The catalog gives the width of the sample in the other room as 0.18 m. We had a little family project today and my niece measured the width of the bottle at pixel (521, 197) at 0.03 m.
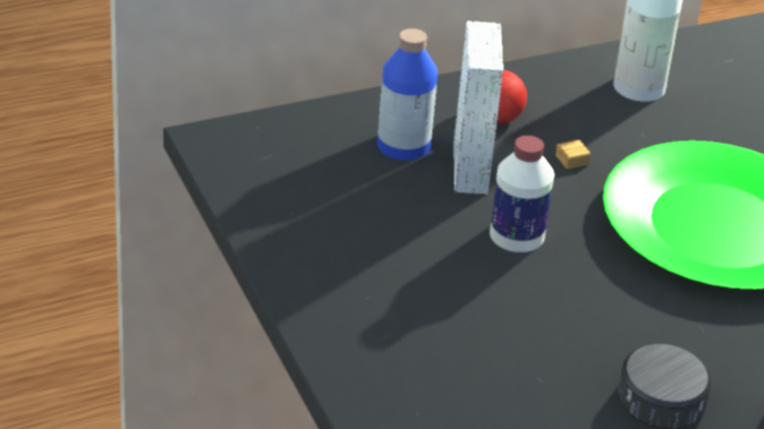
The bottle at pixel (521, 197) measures 0.03 m across.
